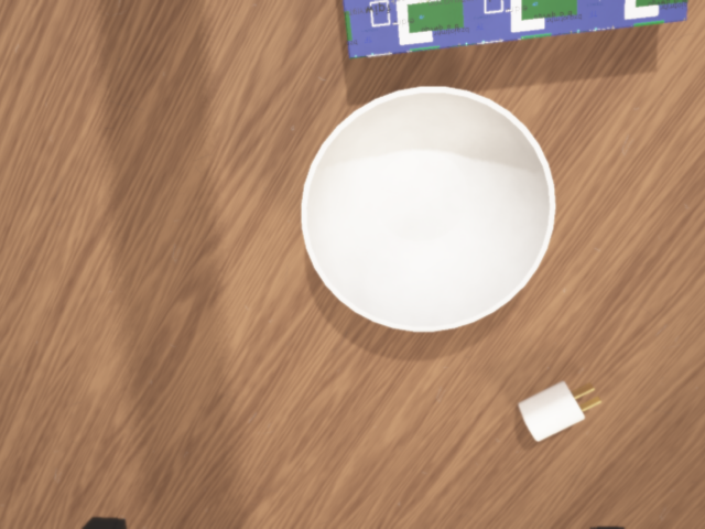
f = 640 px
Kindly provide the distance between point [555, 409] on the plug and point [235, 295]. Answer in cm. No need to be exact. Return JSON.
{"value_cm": 25}

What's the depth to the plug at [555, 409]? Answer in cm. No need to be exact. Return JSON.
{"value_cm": 47}

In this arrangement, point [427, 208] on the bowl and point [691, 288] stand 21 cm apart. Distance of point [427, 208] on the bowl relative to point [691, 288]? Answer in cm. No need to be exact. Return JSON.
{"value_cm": 21}

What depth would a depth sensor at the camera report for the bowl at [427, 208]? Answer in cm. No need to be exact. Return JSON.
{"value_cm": 45}

